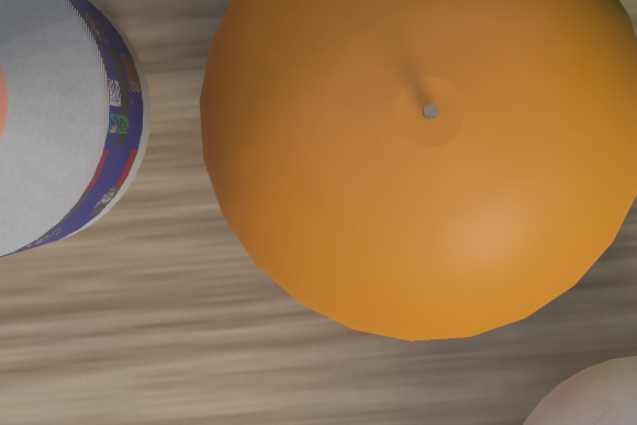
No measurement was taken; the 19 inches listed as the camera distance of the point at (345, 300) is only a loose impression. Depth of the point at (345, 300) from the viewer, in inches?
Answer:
15 inches
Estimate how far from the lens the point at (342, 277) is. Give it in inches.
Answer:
14.8 inches
